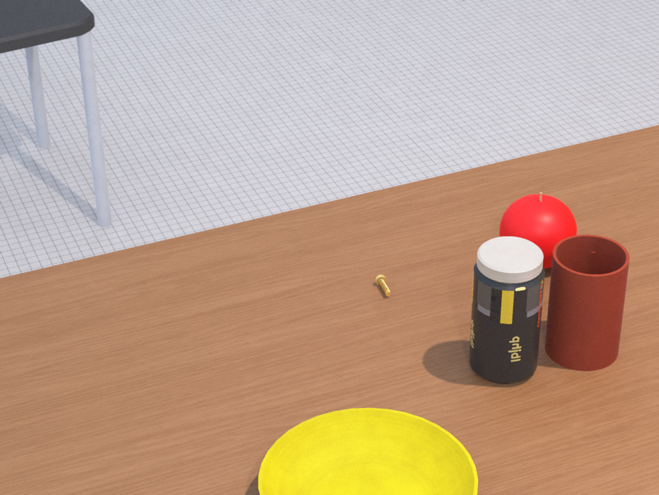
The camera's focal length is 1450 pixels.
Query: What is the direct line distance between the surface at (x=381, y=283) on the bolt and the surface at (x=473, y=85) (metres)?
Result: approx. 2.04 meters
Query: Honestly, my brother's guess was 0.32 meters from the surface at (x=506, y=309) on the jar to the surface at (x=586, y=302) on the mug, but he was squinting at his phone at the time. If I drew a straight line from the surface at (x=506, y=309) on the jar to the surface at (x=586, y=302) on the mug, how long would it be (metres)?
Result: approx. 0.08 meters
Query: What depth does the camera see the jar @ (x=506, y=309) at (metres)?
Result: approx. 1.35 meters
